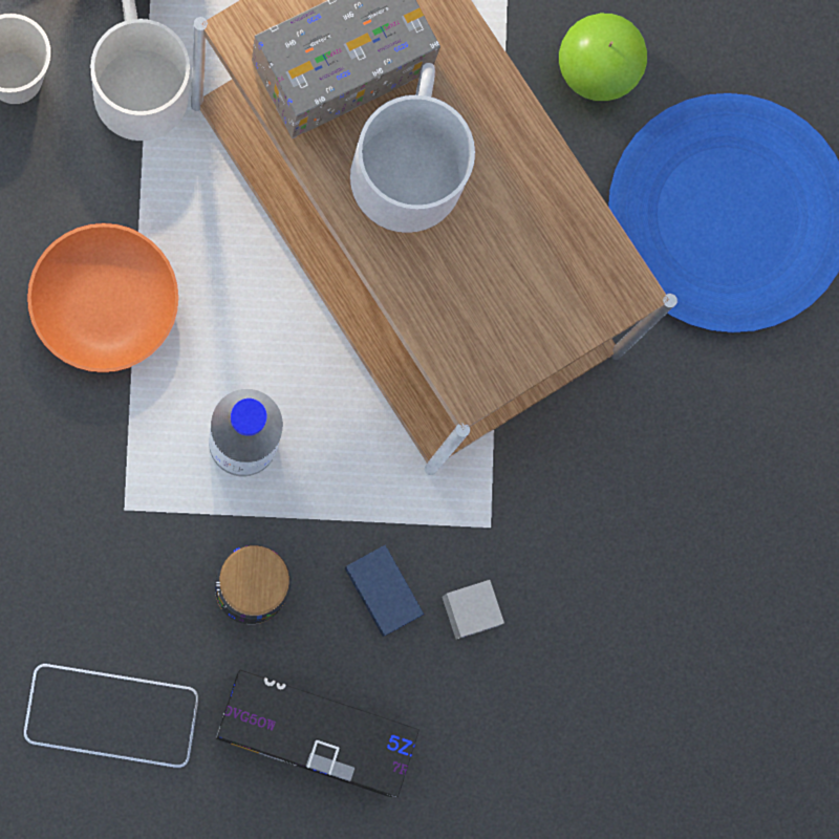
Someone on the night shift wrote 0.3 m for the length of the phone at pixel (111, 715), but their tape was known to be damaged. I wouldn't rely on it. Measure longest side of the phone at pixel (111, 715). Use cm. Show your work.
Distance ≈ 227.4 cm
Edges: (29, 702), (193, 729)
Size in the image = √((193 − 29)² + (729 − 702)²) = 166 px
Focal length ≈ 2590 px
Real size = distance × size in the image / focal length = 227.4 × 166 / 2590 = 14.6 cm
